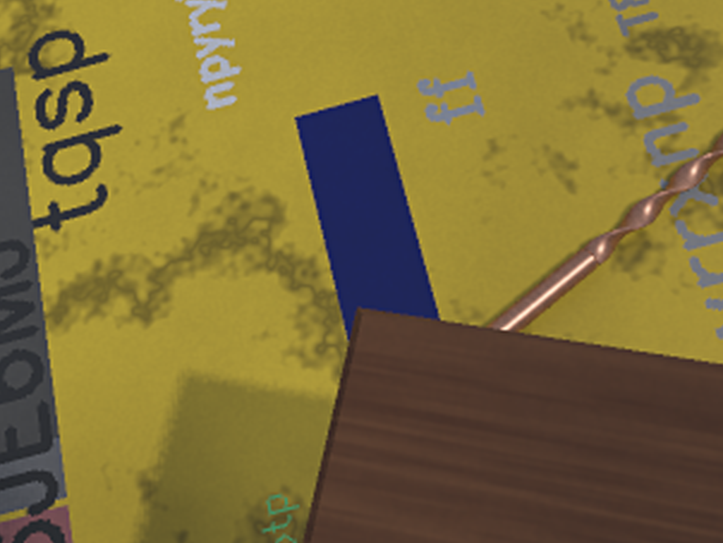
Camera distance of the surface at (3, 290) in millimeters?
Its depth is about 174 millimeters.

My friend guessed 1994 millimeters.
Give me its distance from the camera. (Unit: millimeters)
That's 174 millimeters.

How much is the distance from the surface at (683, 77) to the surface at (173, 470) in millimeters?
Around 95 millimeters.

